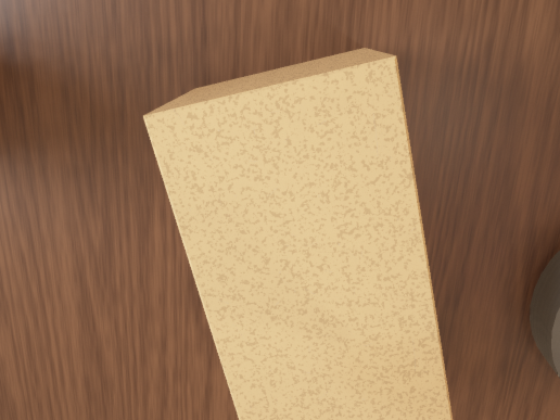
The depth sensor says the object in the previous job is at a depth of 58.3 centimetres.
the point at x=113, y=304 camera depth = 27.2 centimetres
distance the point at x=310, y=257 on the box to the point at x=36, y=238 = 16.5 centimetres
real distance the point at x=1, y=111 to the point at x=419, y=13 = 19.8 centimetres
